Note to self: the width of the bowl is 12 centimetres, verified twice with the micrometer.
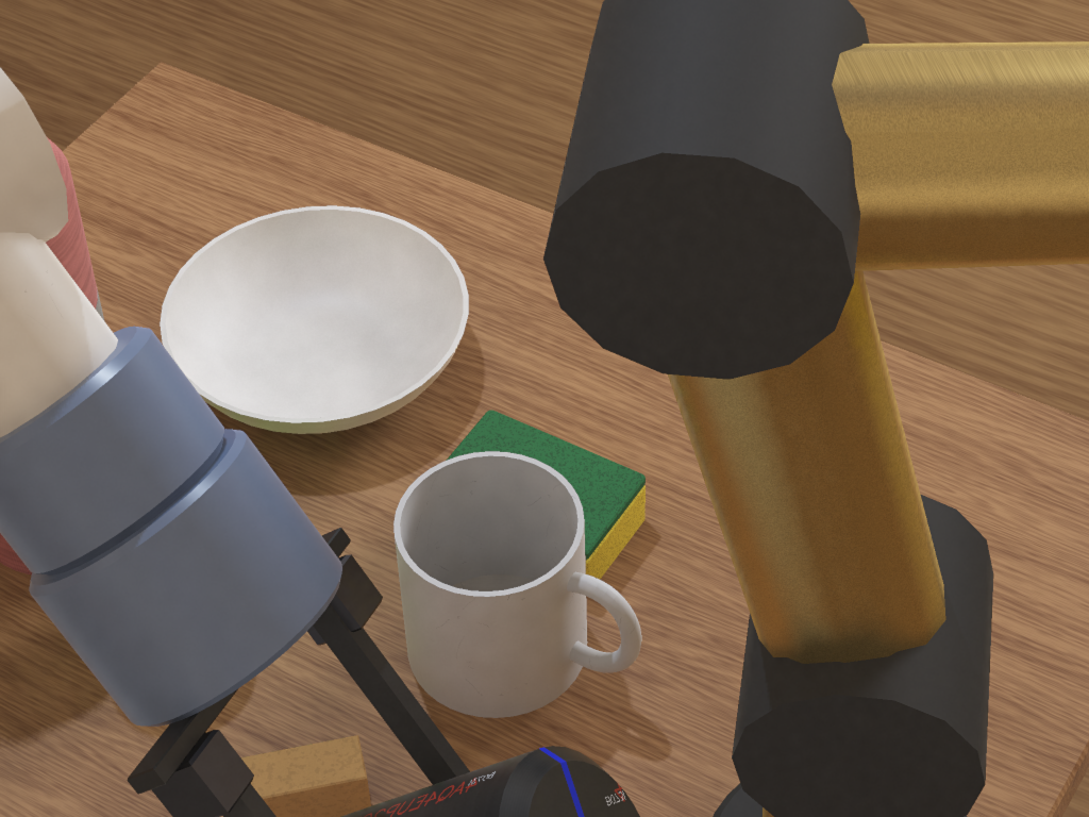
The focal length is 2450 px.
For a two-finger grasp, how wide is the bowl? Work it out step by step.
True size = 12.0 cm (your figure)
There's nothing to calculate: the width is 12.0 cm.
